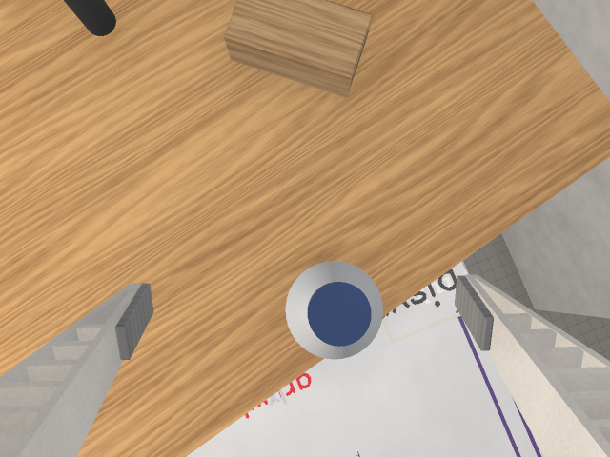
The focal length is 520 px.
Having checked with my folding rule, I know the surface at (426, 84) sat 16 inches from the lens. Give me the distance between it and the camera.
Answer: 16 inches
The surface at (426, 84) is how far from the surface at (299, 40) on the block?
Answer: 4.2 inches
